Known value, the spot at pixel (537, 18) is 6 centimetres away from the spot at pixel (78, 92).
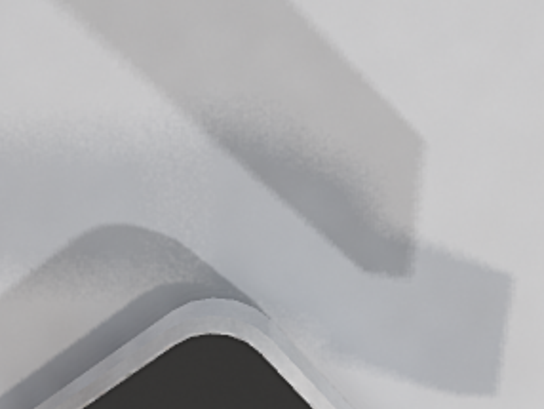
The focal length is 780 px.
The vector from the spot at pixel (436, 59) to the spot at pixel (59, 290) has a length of 6 centimetres.
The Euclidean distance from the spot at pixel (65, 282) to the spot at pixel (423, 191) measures 5 centimetres.
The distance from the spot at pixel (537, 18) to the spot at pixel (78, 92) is 6 centimetres.
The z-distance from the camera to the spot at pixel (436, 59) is 10 centimetres.
